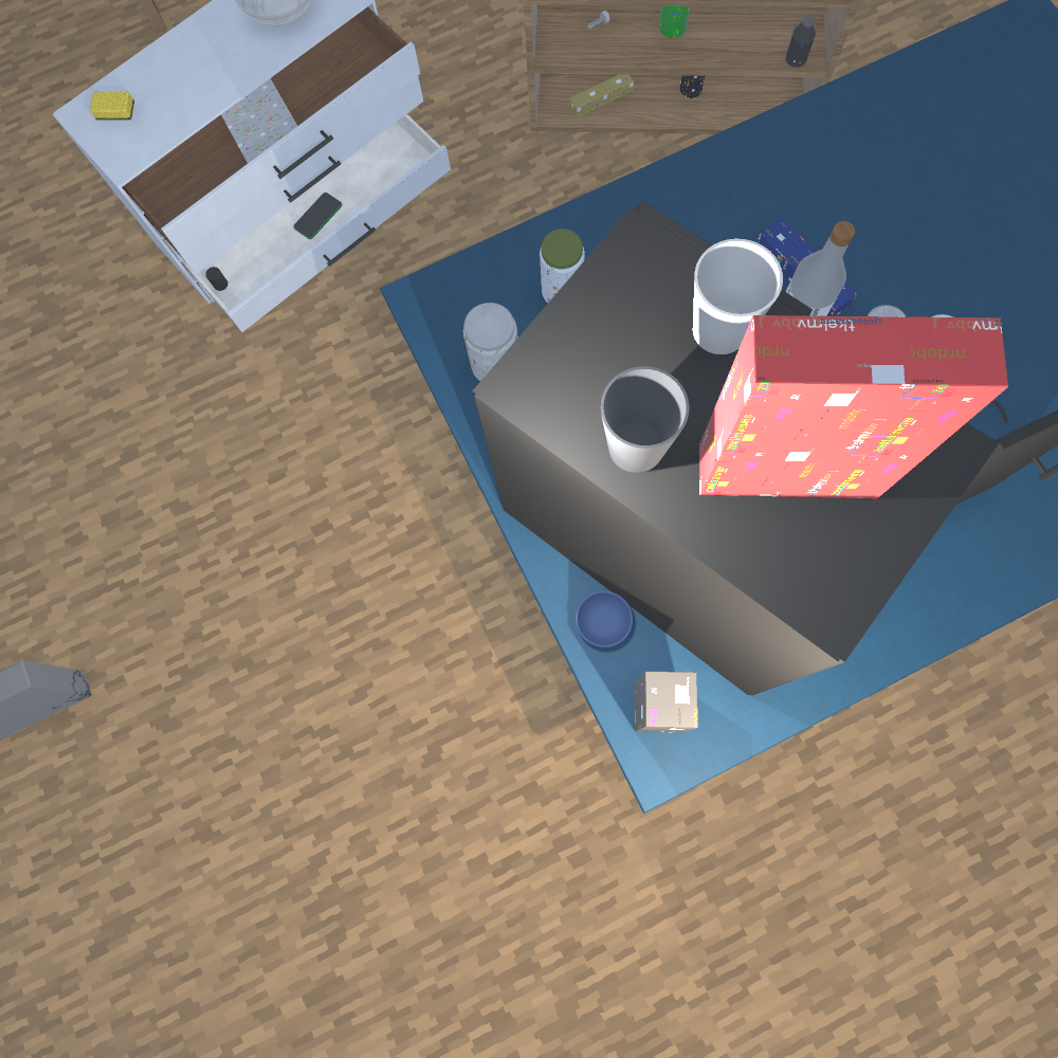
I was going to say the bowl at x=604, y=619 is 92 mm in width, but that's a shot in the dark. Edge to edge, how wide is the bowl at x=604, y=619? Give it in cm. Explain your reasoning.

Depth ≈ 138.5 cm
Edge pixels: (576, 619), (632, 619)
Span in pixels = 632 − 576 = 56 px
Focal length ≈ 870 px
True span = depth × span in pixels ÷ focal length = 138.5 × 56 ÷ 870 = 8.9 cm
